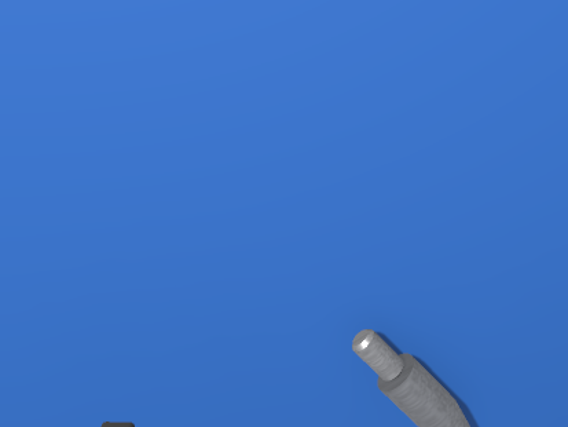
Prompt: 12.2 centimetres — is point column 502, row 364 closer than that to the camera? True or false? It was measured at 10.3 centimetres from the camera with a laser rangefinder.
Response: true

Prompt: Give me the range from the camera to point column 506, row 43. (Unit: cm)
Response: Point column 506, row 43 has a depth from the camera of 8.2 centimetres.

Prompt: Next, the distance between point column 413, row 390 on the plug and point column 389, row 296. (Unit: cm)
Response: The straight-line distance between point column 413, row 390 on the plug and point column 389, row 296 is 1.3 centimetres.

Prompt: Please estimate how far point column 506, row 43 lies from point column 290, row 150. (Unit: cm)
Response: In the real scene, point column 506, row 43 and point column 290, row 150 are separated by 2.9 centimetres, point to point.

